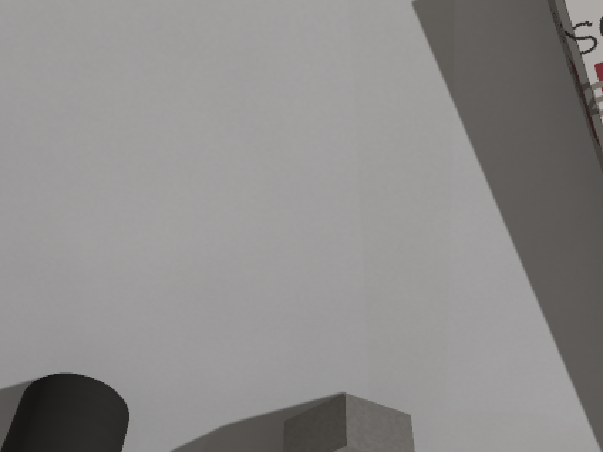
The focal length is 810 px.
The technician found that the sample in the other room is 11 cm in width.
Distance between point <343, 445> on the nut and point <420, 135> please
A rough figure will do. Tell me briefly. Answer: Around 6 cm.
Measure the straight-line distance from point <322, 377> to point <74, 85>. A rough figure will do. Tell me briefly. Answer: Approximately 7 cm.
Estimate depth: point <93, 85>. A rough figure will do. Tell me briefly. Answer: 12 cm from the camera.
